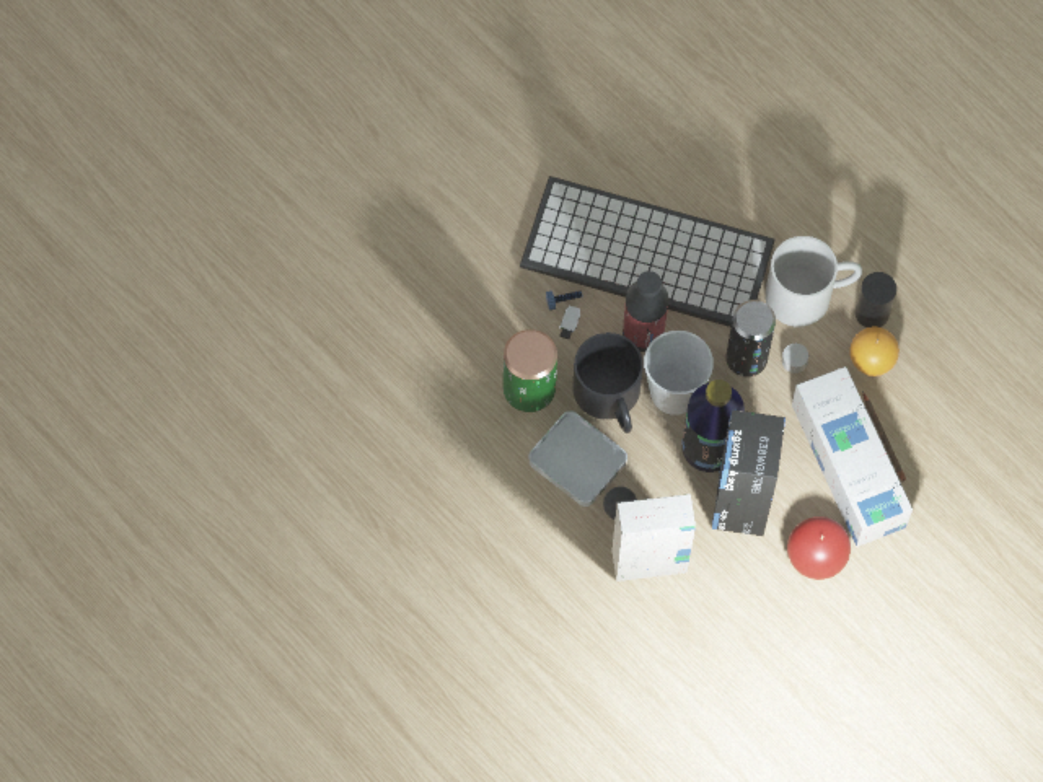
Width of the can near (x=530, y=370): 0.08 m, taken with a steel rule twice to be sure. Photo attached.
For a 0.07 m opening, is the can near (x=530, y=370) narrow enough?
Nope
